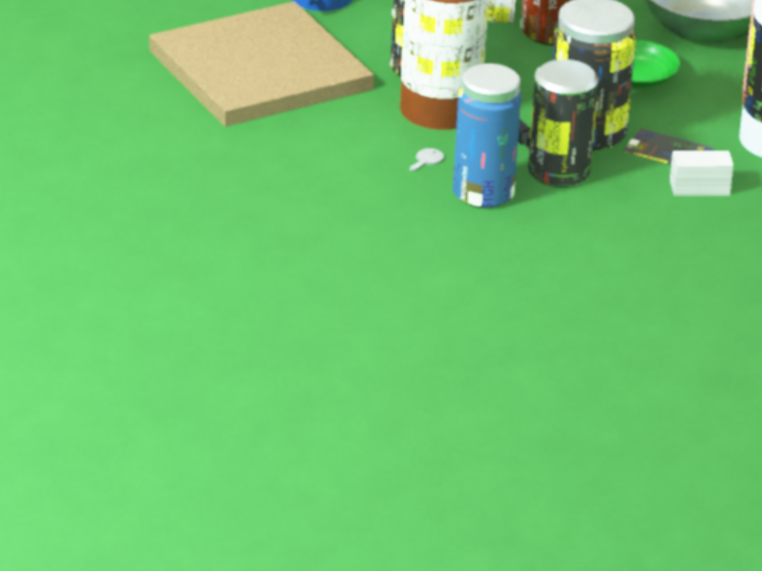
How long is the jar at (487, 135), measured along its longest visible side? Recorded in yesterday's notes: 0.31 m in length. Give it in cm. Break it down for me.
Actual size = 31.0 cm (given)
No estimate is needed, so the answer is 31.0 cm.
